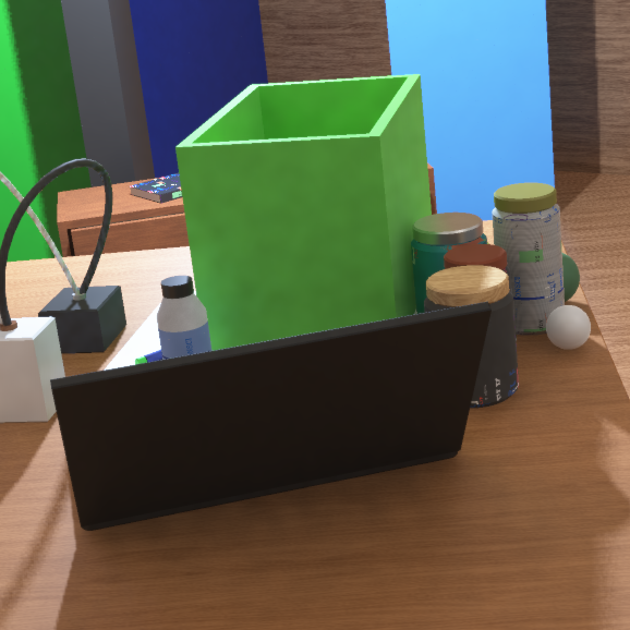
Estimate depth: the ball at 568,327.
50.7 inches
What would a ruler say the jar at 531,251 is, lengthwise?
5.9 inches
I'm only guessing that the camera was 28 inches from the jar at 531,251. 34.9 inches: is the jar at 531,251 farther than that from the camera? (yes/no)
yes
